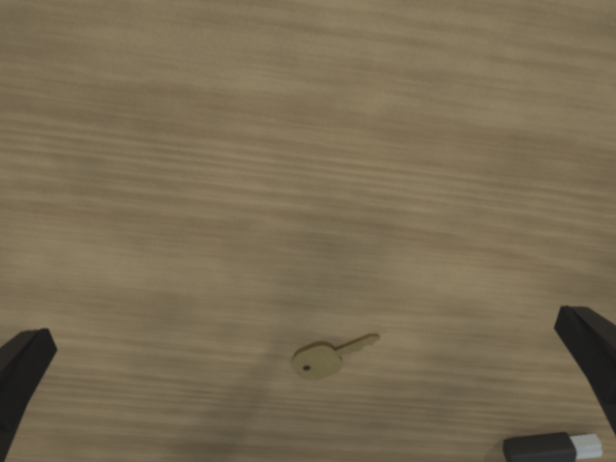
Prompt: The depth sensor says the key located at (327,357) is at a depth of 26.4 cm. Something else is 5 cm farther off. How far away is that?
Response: 31.4 cm

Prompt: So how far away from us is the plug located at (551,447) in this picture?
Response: 29.9 cm

